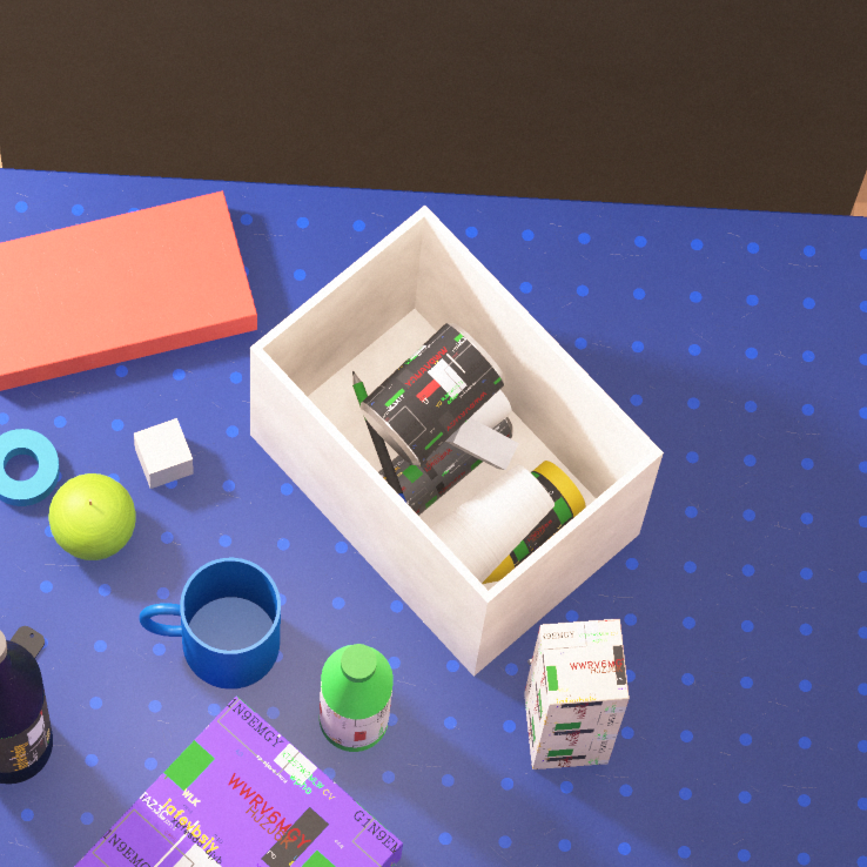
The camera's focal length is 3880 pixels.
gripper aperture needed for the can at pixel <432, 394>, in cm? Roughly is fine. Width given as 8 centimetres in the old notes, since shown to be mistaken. Roughly 7 centimetres.
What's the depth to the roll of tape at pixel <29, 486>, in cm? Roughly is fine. Roughly 346 centimetres.
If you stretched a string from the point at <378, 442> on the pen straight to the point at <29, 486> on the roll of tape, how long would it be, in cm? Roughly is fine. Roughly 32 centimetres.
